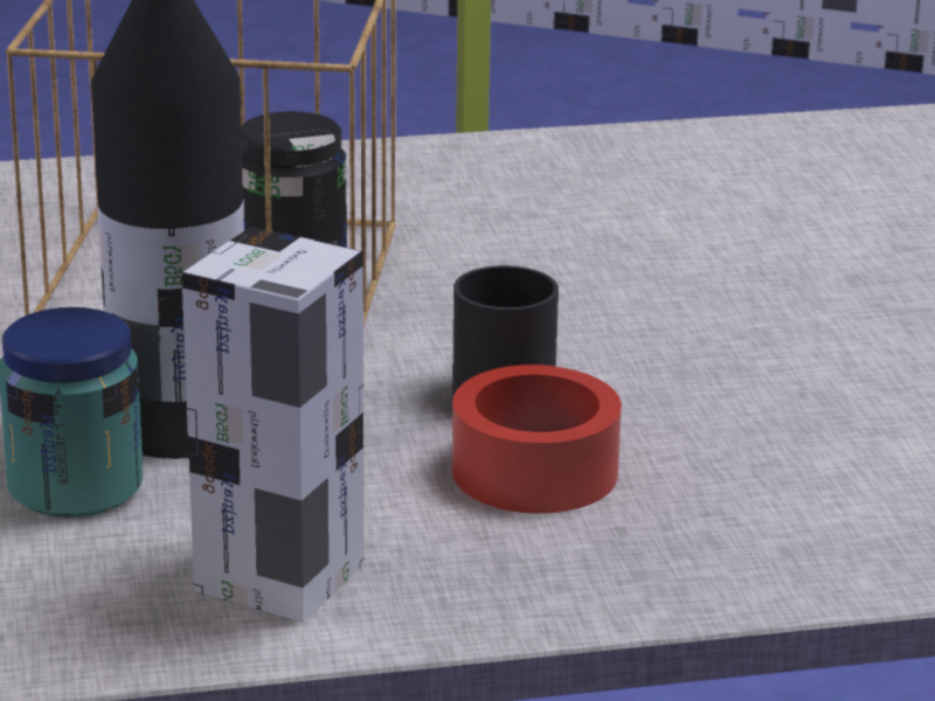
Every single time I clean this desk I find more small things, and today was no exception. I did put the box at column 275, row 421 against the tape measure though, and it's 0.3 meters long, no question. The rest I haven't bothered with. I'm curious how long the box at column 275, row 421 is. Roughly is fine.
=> 0.3 meters
